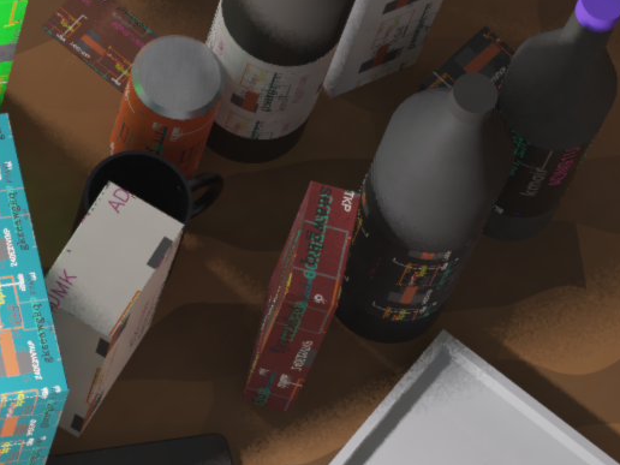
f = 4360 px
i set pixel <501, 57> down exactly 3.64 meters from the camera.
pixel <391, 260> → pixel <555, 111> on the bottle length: 0.18 meters
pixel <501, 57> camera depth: 3.64 meters
